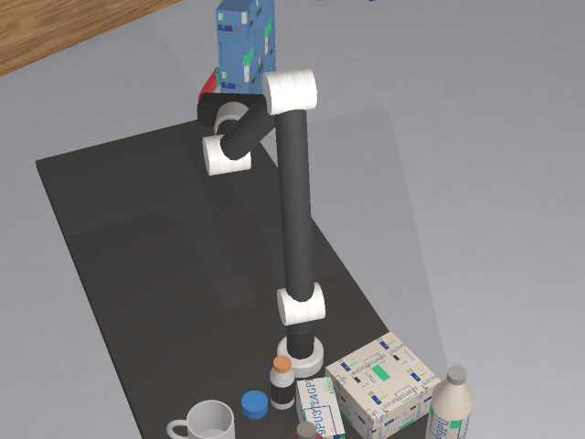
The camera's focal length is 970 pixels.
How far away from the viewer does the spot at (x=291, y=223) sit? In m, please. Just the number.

1.58

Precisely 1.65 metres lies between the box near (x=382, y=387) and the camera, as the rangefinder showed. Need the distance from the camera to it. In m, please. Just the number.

1.65

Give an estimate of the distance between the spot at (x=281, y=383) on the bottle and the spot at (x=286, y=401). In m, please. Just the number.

0.05

